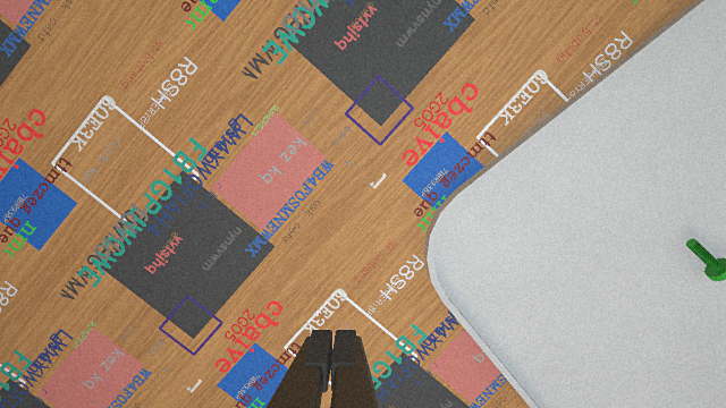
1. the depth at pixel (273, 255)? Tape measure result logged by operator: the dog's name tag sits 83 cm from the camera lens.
Pixel (273, 255) sits 27.8 cm from the camera.
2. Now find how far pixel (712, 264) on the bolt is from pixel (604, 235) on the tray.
The straight-line distance between pixel (604, 235) on the tray and pixel (712, 264) on the bolt is 6.2 cm.
